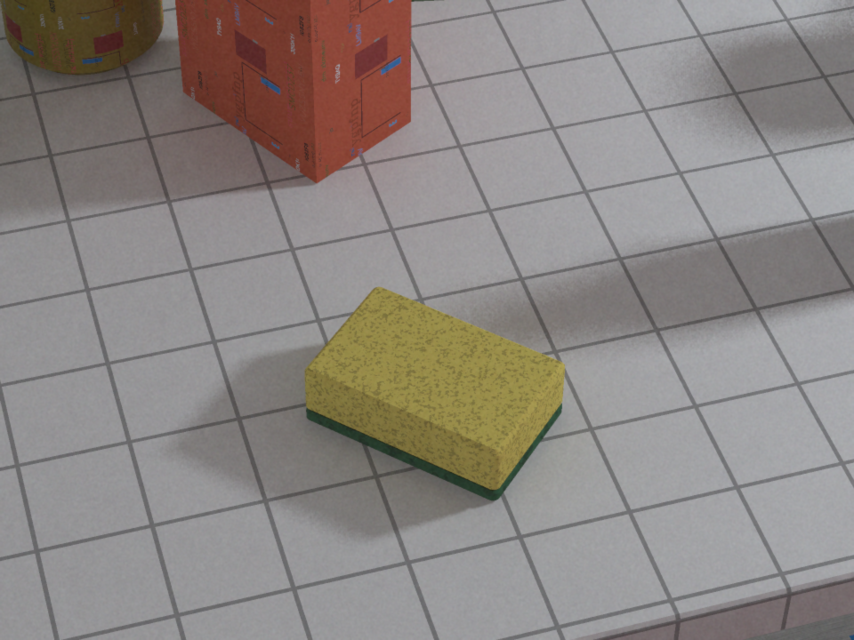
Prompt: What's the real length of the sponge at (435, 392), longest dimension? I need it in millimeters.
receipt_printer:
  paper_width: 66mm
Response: 99mm.

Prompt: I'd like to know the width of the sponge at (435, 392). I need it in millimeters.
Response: 66mm.

